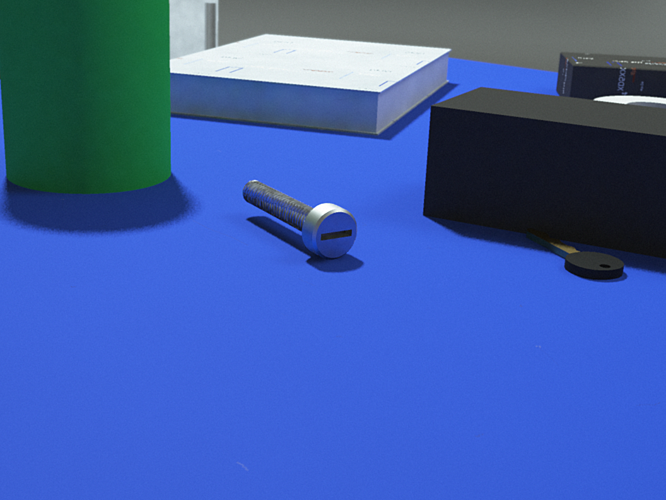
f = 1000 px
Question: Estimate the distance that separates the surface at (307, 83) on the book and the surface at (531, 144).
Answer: About 21.8 cm.

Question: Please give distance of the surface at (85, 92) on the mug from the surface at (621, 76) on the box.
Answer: About 39.5 cm.

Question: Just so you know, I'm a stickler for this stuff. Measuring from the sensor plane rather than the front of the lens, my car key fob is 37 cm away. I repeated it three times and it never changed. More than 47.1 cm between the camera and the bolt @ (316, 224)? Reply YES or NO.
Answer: NO.

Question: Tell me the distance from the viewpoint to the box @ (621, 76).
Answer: About 66.8 cm.

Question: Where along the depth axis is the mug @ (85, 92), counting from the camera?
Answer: About 41.1 cm.

